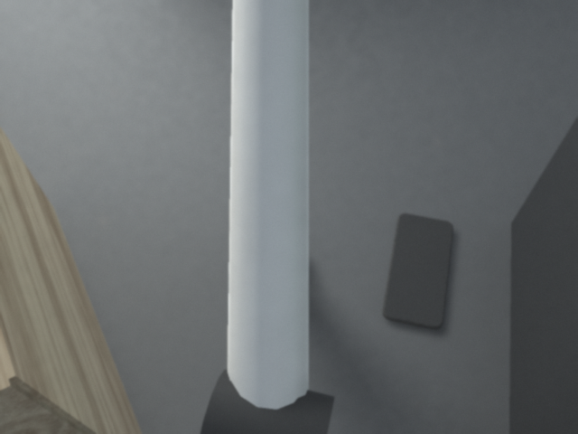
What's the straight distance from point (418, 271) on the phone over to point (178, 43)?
51 cm
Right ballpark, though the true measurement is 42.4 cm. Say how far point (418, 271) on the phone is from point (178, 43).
42.4 cm
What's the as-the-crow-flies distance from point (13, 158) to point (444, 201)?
43.1 cm
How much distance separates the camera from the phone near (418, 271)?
61.8 cm
